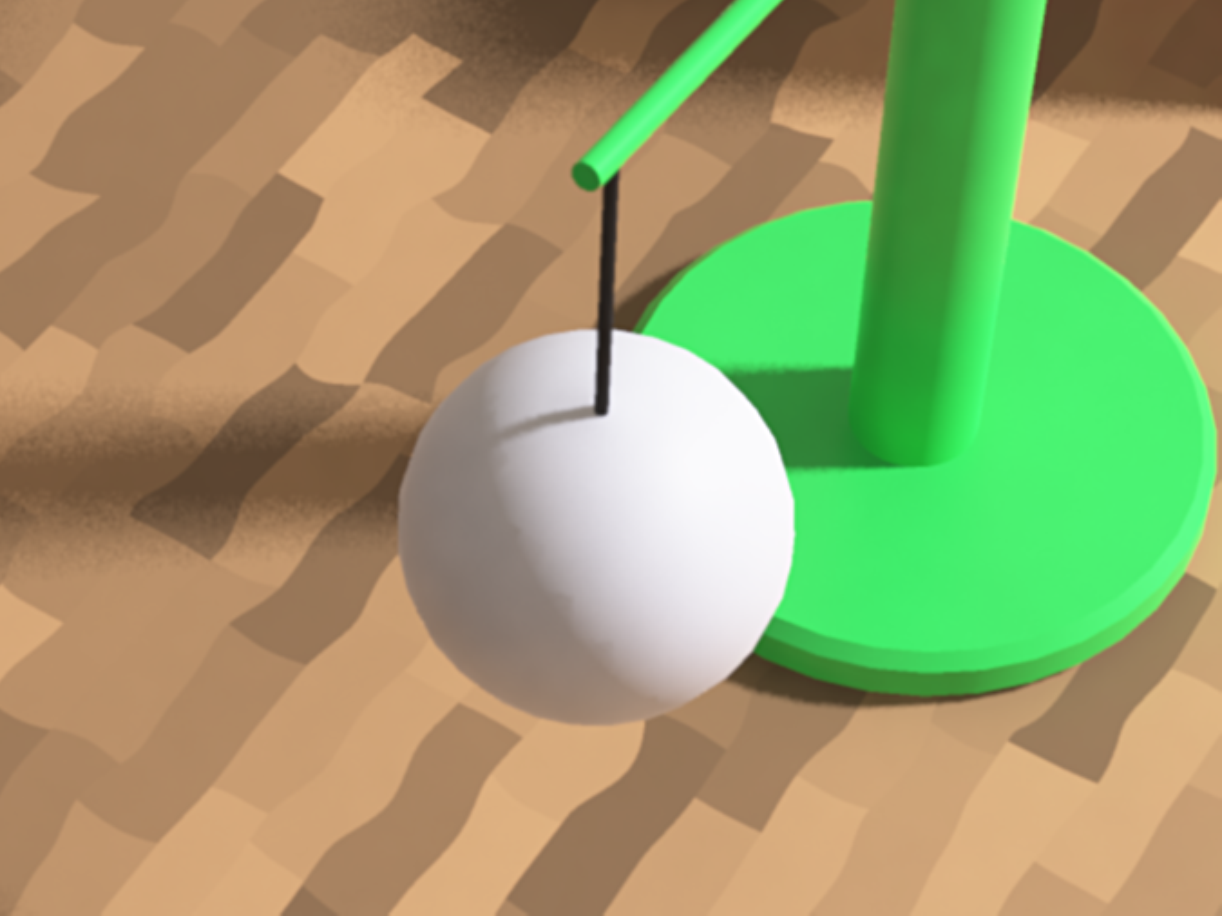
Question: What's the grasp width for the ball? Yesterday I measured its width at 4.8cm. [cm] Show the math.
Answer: Actual size ≈ 4.8 cm (your figure)
No estimate is needed, so the answer is 4.8 cm.
